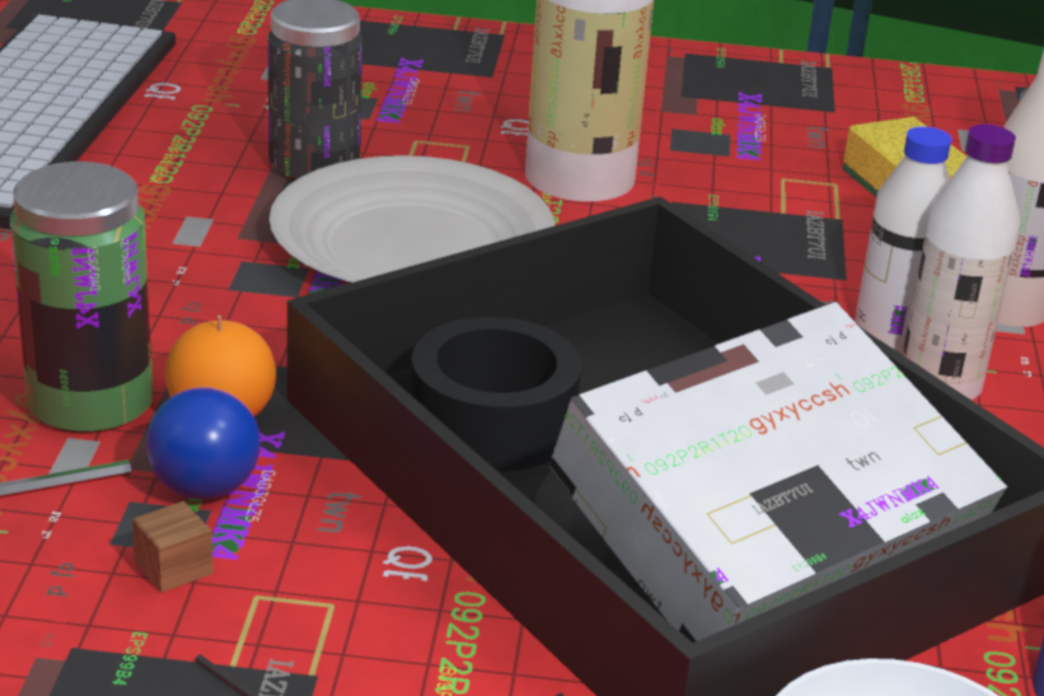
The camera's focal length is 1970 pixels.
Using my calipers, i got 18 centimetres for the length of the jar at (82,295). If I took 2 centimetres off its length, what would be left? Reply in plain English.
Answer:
That comes to 16 centimetres.
